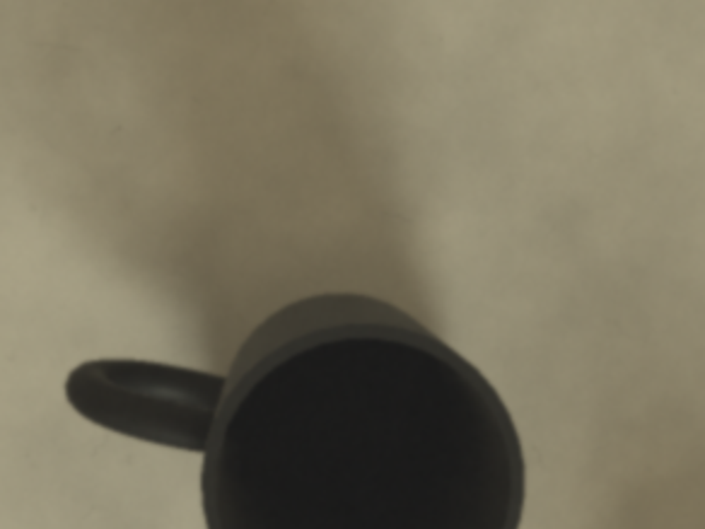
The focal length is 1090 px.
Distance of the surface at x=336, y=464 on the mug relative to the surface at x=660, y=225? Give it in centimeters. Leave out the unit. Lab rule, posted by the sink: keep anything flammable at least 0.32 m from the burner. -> 11.4
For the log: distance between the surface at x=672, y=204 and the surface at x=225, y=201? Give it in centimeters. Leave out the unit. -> 12.6
